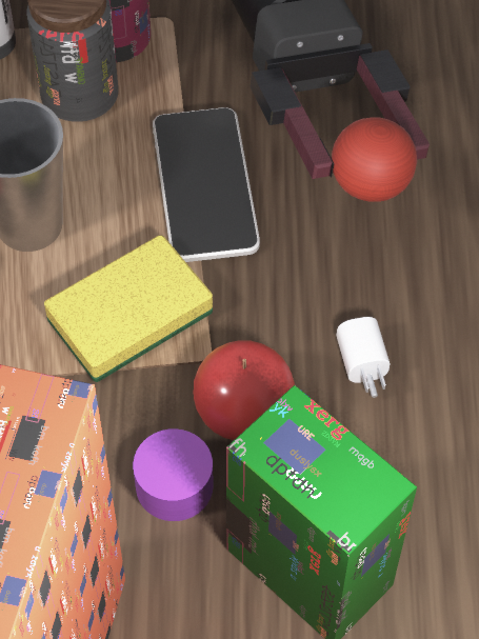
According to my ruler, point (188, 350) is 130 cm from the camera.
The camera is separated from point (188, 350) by 130 cm.
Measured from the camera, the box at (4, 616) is 84 cm away.
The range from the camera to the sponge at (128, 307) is 128.7 cm.
